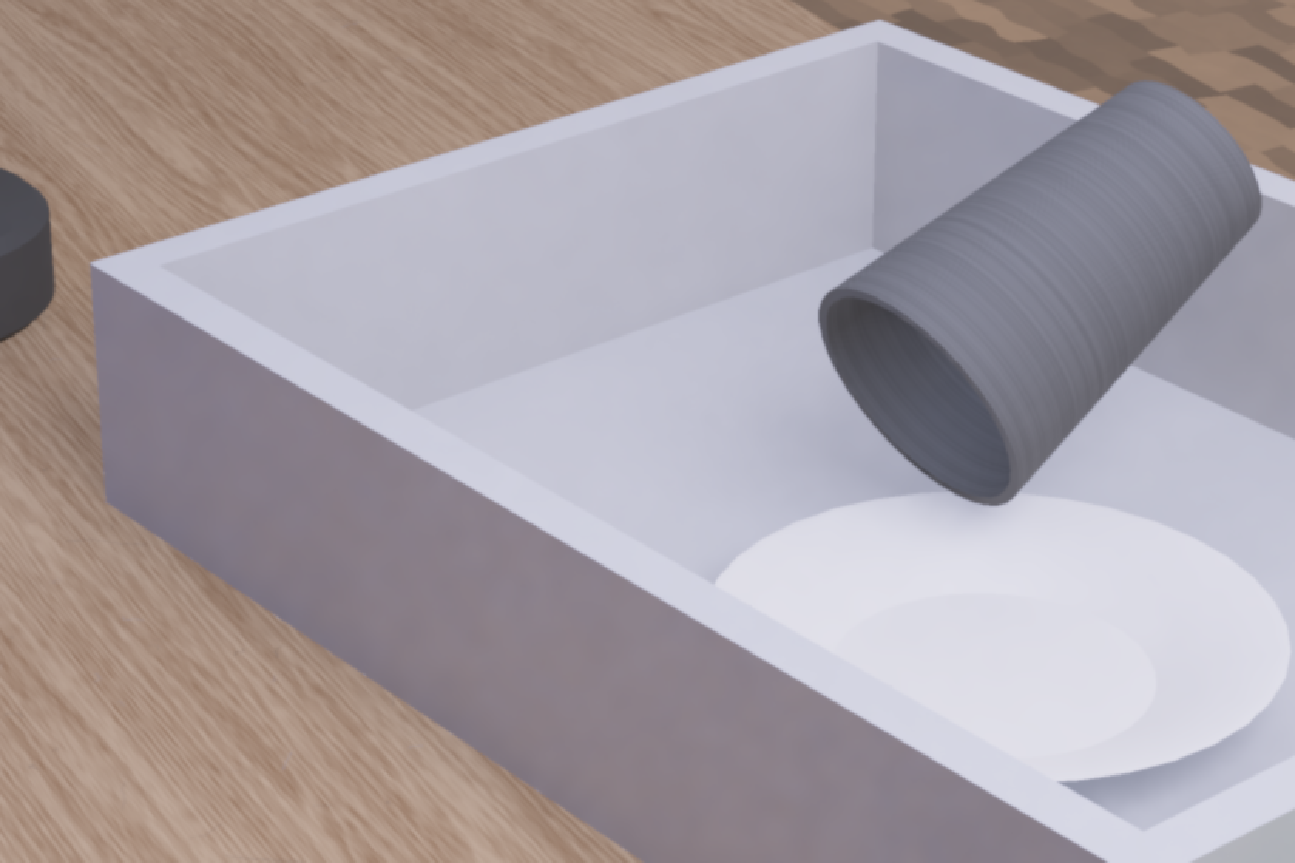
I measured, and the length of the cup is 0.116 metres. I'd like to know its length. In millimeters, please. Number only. 116
